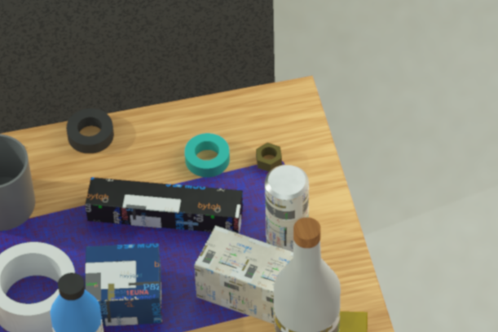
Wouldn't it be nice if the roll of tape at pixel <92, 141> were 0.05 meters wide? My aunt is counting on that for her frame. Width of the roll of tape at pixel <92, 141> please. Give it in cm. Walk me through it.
Distance from the camera: about 273.5 cm
Edge pixels: (67, 134), (113, 127)
Apparent size = sqrt((113 - 67)^2 + (134 - 127)^2) = 47 px
Focal length: about 2100 px
Physical size = distance from the camera * apparent size / focal length = 273.5 * 47 / 2100 = 6.1 cm
